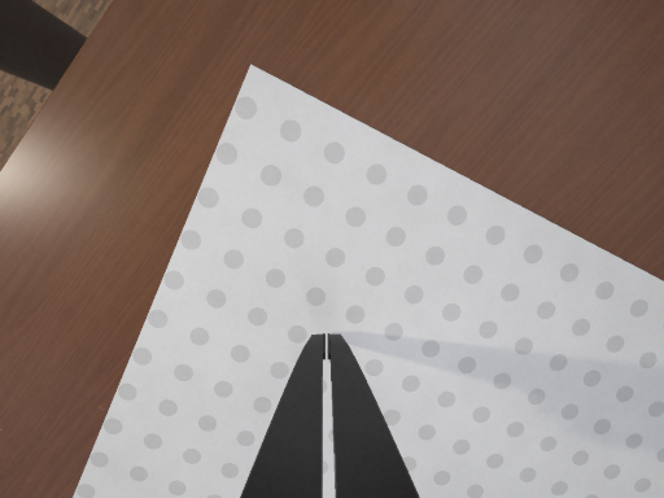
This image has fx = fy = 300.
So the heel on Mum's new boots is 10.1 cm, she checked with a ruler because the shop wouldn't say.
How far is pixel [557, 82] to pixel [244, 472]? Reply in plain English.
My estimate is 26.6 cm.

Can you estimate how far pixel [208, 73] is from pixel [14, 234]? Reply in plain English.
Looks like 12.5 cm.

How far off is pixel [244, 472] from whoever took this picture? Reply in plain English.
Depth: 17.7 cm.

